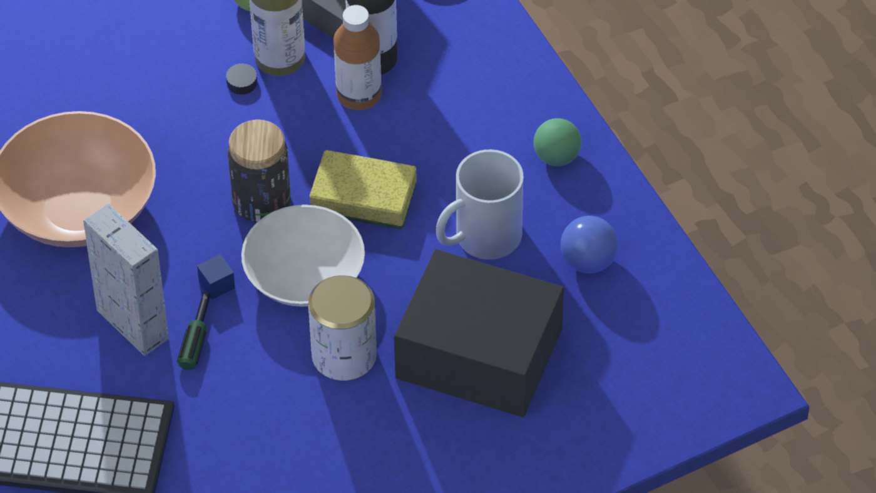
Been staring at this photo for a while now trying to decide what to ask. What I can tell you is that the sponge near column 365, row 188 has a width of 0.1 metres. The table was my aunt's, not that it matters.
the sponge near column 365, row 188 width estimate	0.1 metres.
